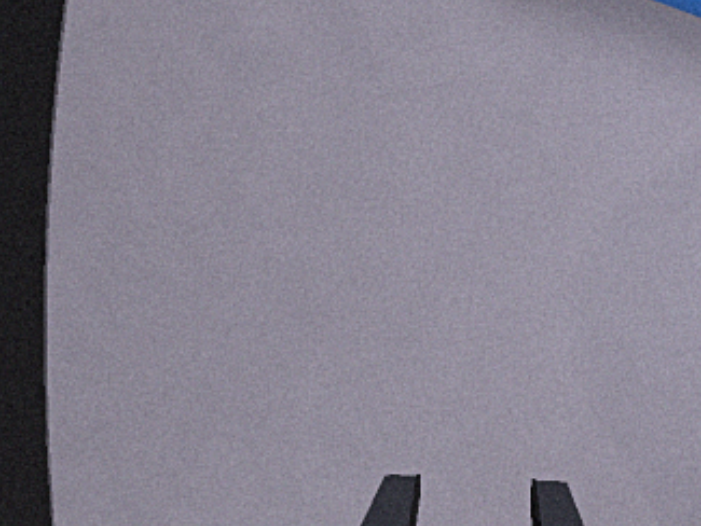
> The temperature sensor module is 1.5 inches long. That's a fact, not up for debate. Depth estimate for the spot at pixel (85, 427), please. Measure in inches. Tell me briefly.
Measured from the camera, the spot at pixel (85, 427) is 8.7 inches away.
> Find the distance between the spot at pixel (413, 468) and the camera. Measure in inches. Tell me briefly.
The distance from the camera to the spot at pixel (413, 468) is 8.2 inches.
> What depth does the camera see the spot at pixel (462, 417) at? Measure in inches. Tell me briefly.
The range from the camera to the spot at pixel (462, 417) is 8 inches.
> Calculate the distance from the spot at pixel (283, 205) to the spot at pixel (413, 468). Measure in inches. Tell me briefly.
From the spot at pixel (283, 205) to the spot at pixel (413, 468) it is 2.8 inches.
